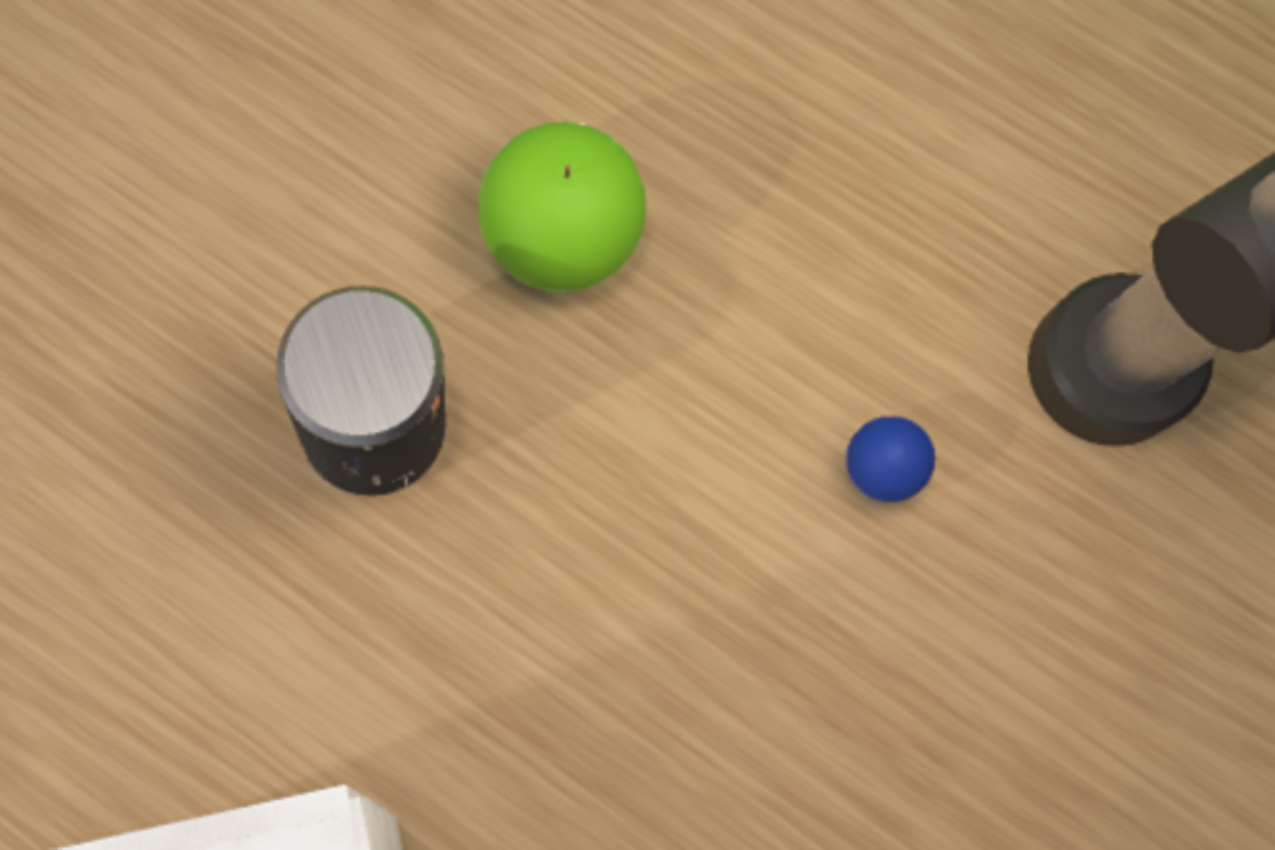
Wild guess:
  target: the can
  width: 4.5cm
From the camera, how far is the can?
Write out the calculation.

Real size ≈ 7.1 cm
Opposite edges: (281, 390), (443, 390)
Size in the image = 443 - 281 = 162 px
Focal length ≈ 1620 px
Distance = focal length · real size / size in the image = 1620 · 7.1 / 162 = 71.0 cm
